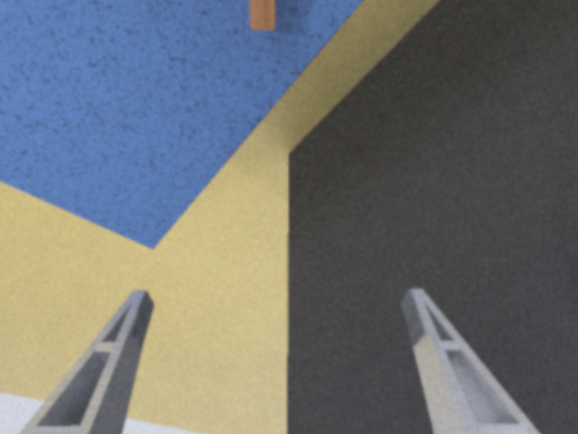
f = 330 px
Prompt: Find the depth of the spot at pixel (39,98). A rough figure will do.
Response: The spot at pixel (39,98) sits about 0.4 m away.

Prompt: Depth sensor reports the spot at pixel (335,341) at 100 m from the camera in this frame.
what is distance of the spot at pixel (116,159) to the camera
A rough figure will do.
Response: Roughly 0.46 m from the viewpoint.

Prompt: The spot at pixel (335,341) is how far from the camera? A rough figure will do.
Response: It looks closer to 0.6 m, so I'd double-check that 100 m.

